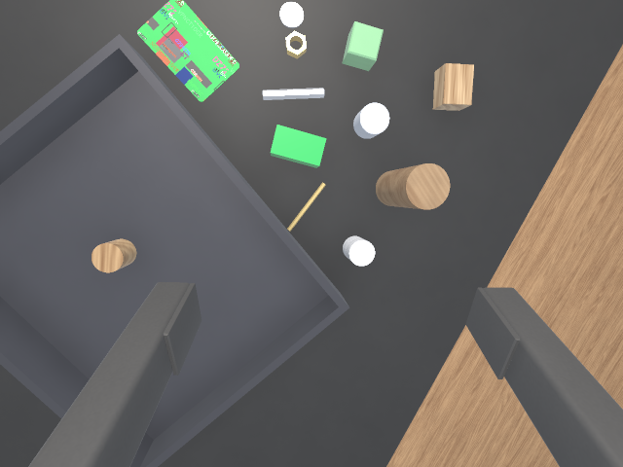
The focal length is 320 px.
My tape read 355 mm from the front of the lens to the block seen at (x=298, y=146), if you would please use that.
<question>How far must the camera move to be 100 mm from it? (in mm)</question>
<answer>255 mm</answer>
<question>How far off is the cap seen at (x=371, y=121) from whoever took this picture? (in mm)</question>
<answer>around 357 mm</answer>
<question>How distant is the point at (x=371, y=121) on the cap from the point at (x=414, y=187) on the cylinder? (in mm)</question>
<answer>around 101 mm</answer>
